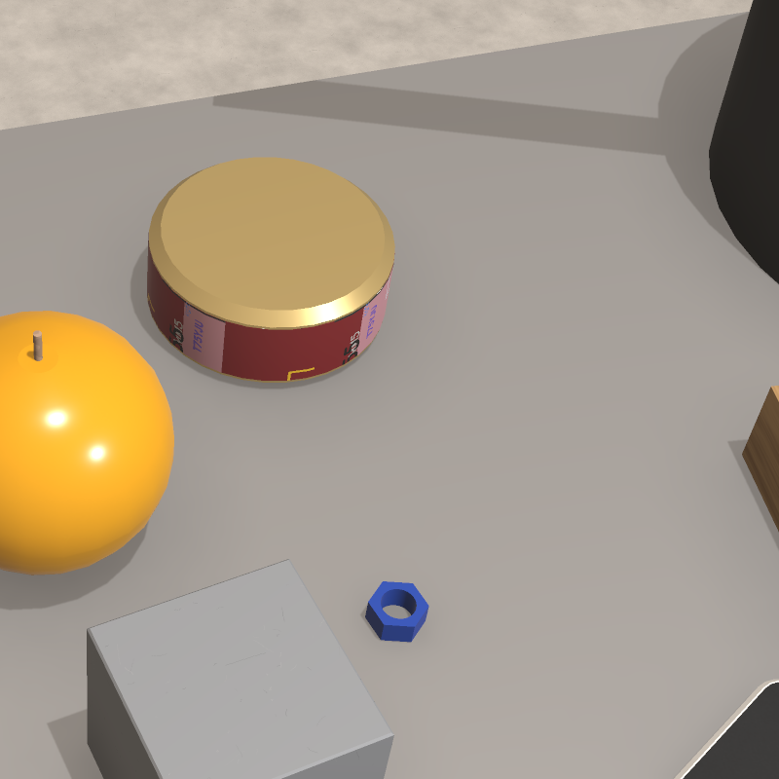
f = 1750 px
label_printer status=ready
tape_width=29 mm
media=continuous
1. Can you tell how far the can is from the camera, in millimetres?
about 586 mm
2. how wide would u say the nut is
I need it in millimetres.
about 18 mm
